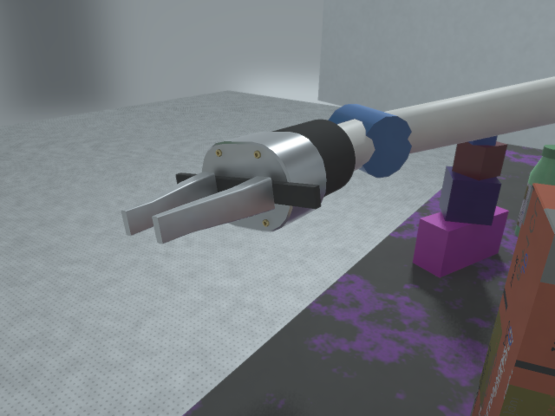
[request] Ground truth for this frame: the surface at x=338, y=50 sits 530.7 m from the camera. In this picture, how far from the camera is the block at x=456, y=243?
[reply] 54.2 centimeters
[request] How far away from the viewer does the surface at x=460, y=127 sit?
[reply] 39.2 centimeters
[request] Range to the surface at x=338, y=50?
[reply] I think there's been a mix-up: it looks like 530.7 centimeters, not 530.7 m.
